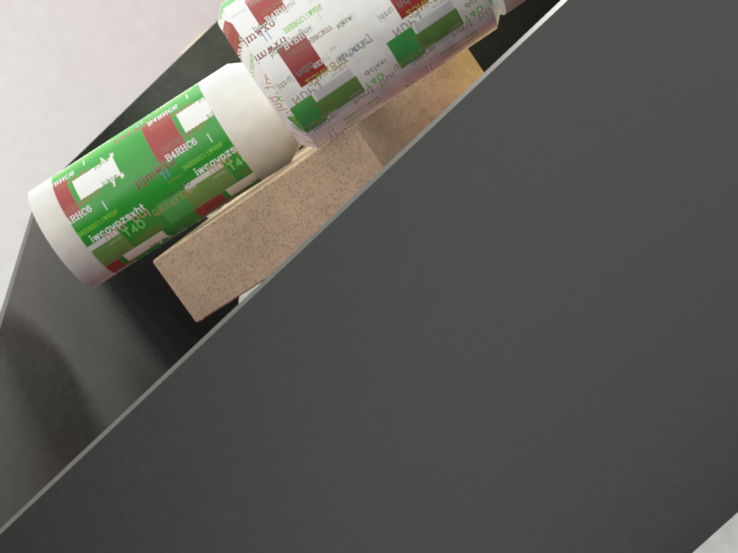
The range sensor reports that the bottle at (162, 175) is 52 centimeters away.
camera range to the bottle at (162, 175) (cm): 52
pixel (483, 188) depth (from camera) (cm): 29.8
